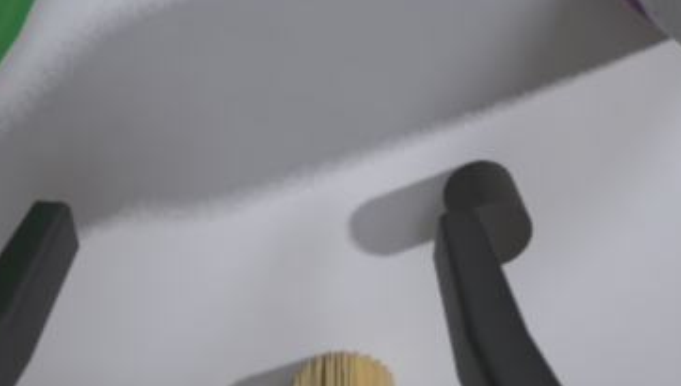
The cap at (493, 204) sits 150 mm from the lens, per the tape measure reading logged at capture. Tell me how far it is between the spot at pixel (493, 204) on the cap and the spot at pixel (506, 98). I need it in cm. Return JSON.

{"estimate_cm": 2.7}

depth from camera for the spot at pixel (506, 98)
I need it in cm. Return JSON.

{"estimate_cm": 15.8}

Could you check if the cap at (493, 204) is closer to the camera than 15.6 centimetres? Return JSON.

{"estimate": true}

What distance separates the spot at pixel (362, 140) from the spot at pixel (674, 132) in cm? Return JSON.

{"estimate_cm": 8.4}

